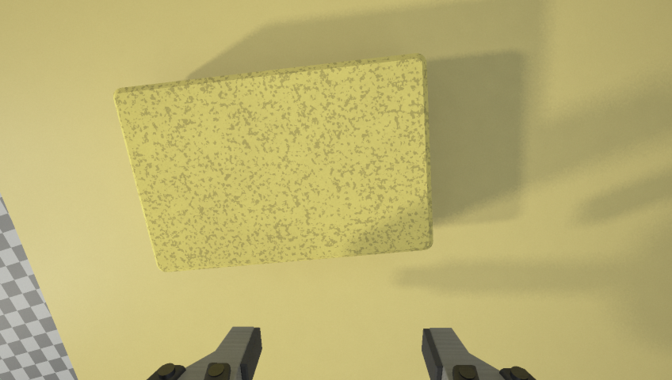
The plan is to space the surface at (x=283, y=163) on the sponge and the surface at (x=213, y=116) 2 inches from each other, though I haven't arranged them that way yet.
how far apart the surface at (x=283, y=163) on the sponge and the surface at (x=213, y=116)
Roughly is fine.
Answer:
About 1 inch
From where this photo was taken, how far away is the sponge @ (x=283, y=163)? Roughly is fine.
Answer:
About 4 inches
